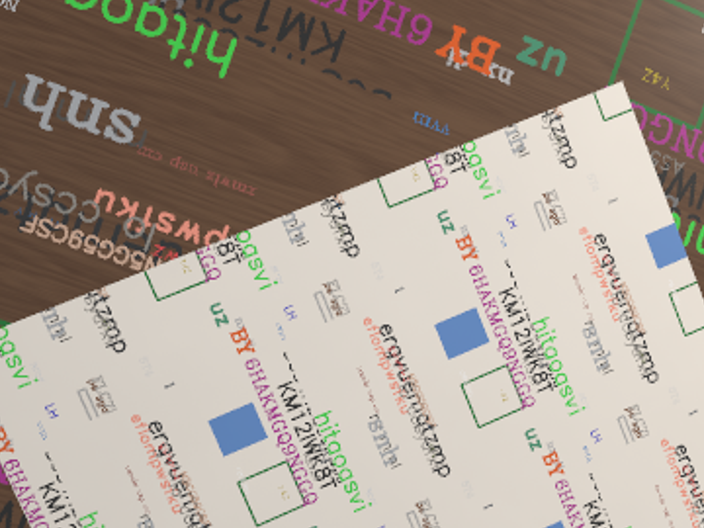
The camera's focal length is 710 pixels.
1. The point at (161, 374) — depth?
about 0.294 metres
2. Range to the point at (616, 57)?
about 0.306 metres
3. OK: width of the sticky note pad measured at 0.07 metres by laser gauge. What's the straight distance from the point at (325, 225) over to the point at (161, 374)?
about 0.09 metres
